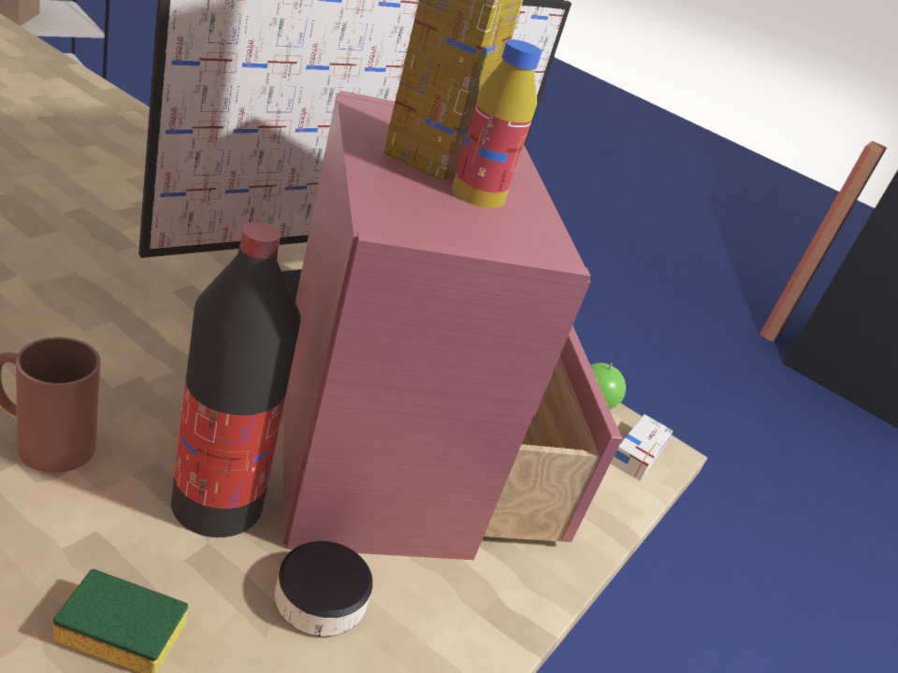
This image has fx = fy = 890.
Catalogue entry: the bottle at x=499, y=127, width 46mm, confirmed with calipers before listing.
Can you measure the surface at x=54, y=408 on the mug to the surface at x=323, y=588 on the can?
The vector from the surface at x=54, y=408 on the mug to the surface at x=323, y=588 on the can has a length of 293mm.
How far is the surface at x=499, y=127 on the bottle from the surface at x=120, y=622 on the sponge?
Between the surface at x=499, y=127 on the bottle and the surface at x=120, y=622 on the sponge, the distance is 501mm.
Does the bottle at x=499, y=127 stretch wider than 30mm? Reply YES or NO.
YES.
